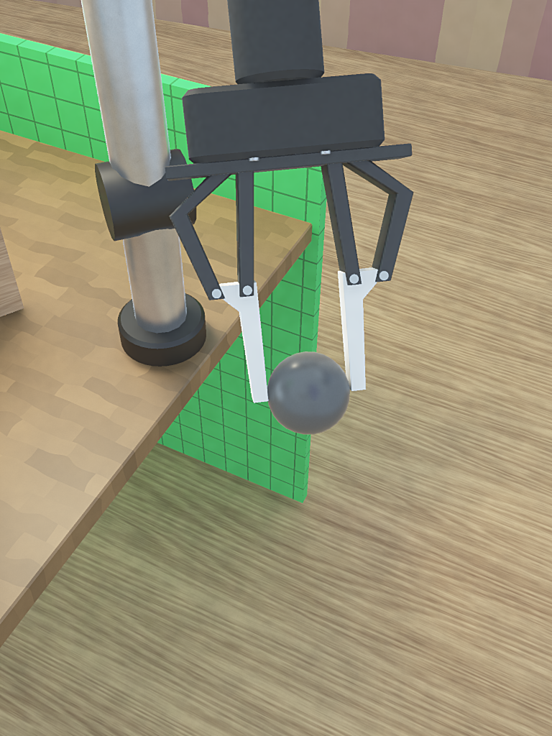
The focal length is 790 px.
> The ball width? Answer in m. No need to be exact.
0.04
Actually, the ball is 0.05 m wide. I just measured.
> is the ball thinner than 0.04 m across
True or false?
False
